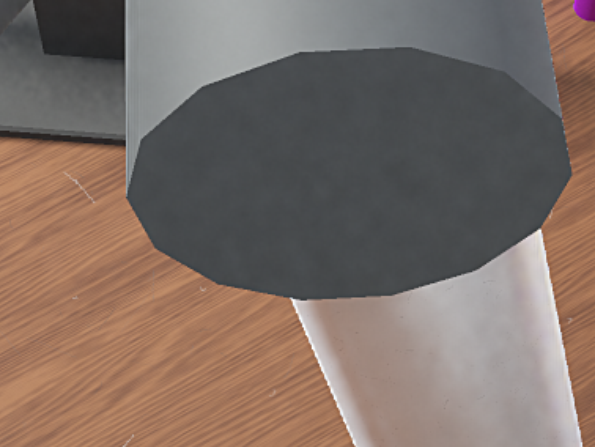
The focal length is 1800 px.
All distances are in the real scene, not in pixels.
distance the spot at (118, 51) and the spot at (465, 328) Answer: 574 mm
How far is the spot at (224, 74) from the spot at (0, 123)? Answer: 668 mm
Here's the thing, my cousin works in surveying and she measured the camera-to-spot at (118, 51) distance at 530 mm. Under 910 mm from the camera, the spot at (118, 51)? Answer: yes
